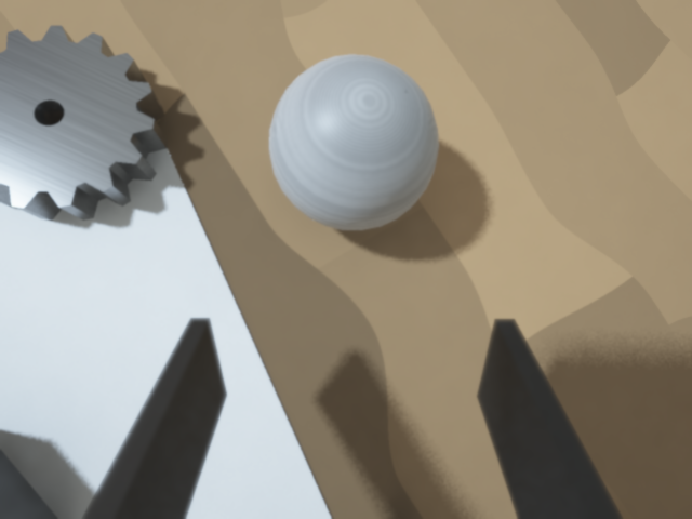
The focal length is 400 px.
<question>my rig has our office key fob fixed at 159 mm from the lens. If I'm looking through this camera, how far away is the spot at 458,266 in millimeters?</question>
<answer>124</answer>
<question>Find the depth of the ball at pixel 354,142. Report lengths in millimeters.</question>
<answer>83</answer>
